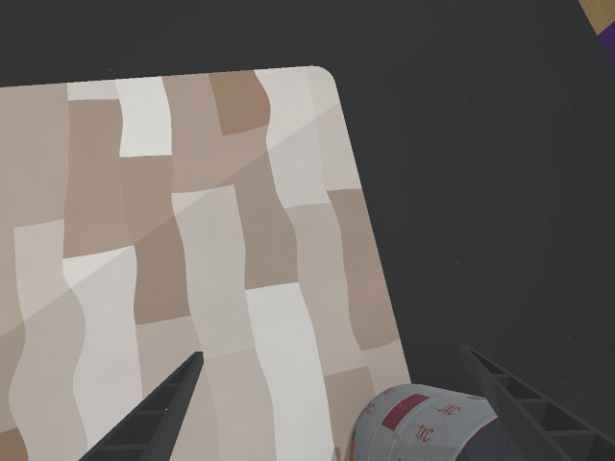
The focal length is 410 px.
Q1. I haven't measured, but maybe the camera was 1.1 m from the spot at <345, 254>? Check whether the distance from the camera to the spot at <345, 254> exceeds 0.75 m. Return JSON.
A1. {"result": false}

